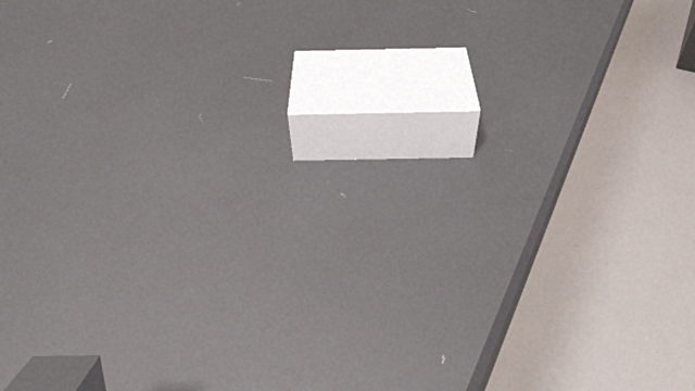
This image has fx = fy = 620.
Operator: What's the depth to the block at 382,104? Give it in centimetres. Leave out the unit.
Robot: 15.6
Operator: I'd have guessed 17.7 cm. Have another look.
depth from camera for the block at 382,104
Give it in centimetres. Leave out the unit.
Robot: 15.6
